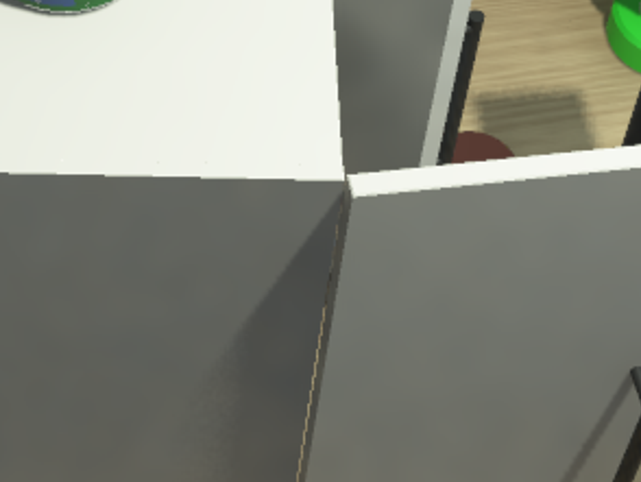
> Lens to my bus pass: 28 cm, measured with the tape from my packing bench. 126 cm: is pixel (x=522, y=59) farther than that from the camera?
Yep
